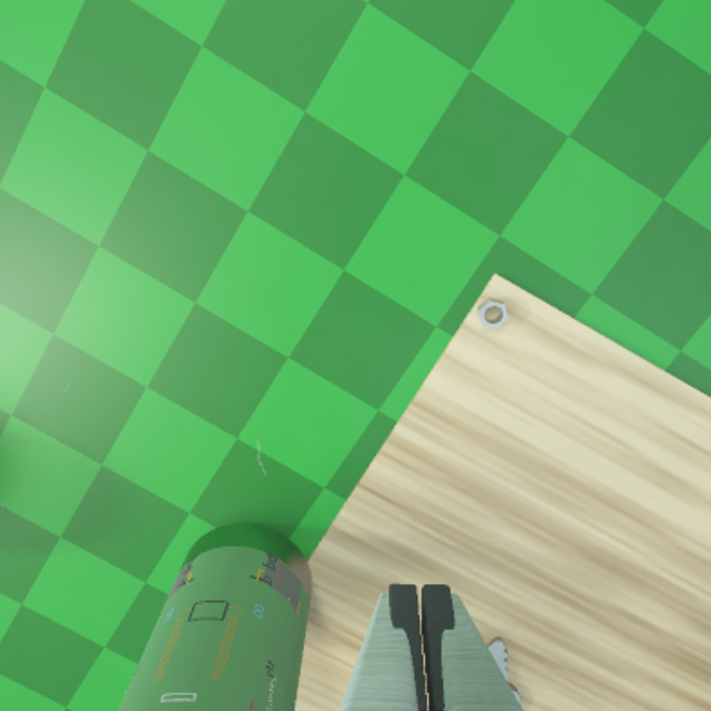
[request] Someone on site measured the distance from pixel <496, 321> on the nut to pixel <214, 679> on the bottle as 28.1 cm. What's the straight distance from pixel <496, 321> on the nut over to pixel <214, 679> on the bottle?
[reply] 28.1 cm.
